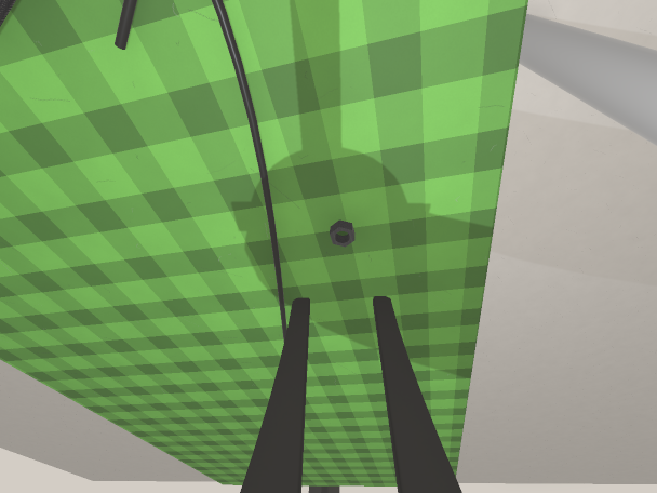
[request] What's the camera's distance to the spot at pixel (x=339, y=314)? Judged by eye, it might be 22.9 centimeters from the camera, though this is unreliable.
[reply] The camera is separated from the spot at pixel (x=339, y=314) by 29.1 centimeters.
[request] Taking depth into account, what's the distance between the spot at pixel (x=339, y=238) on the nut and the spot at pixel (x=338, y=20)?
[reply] Going straight from the spot at pixel (x=339, y=238) on the nut to the spot at pixel (x=338, y=20) covers 12.7 centimeters.
